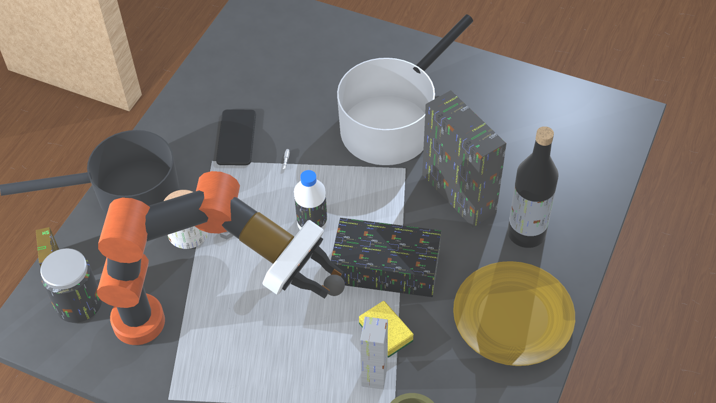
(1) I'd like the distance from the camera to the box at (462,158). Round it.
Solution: 2 metres.
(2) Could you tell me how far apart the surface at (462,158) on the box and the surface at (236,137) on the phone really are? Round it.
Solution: 0.5 metres.
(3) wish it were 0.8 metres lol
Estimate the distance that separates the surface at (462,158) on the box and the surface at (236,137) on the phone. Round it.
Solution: 0.5 metres.
